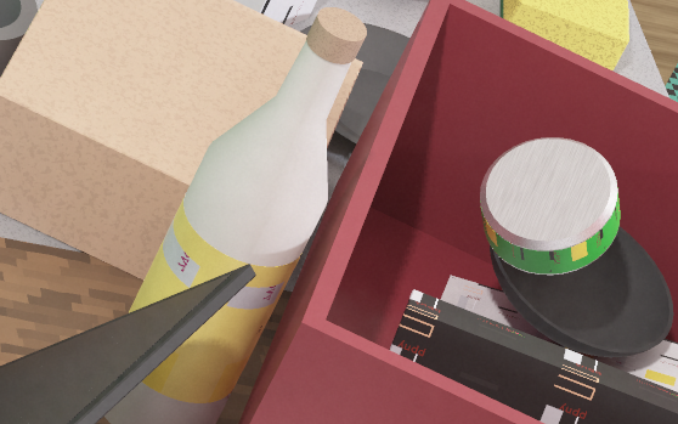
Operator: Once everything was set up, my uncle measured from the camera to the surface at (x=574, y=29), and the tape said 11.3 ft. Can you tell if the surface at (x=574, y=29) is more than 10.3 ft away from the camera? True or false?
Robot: true
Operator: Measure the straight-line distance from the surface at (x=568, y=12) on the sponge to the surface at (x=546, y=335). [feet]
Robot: 1.6 ft
